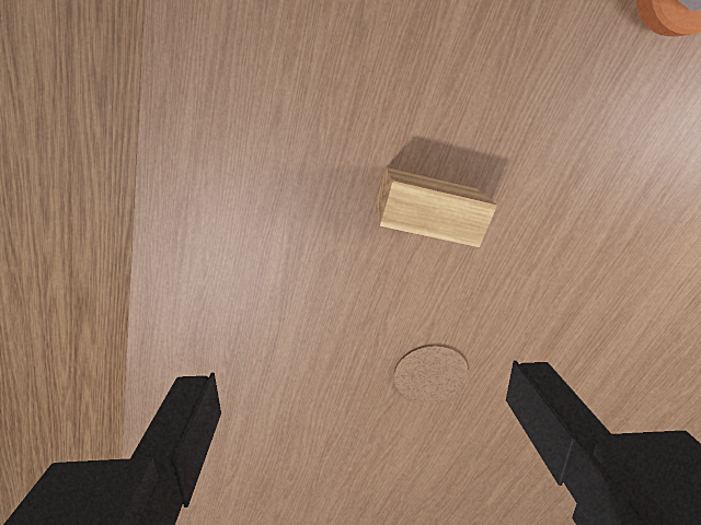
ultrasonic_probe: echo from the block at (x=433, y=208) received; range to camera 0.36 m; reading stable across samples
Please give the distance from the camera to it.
0.36 m

